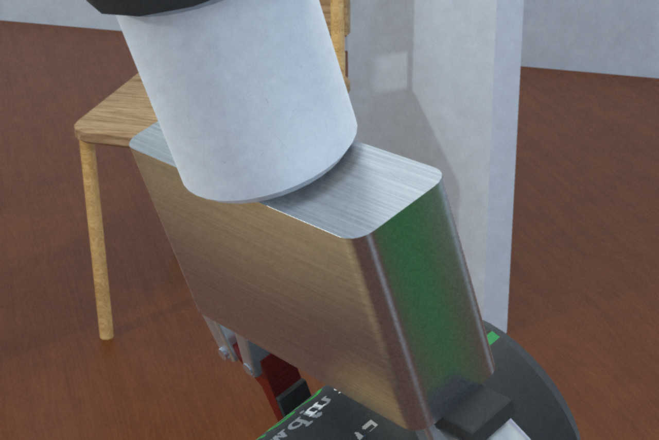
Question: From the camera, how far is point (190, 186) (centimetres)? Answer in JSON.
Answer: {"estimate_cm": 35.6}

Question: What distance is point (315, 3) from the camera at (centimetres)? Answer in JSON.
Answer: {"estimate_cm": 33.9}

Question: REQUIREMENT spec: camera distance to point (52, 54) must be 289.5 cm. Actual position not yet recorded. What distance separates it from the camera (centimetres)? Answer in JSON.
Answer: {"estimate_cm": 425.7}

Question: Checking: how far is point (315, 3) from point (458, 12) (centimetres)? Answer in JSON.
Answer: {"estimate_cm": 223}

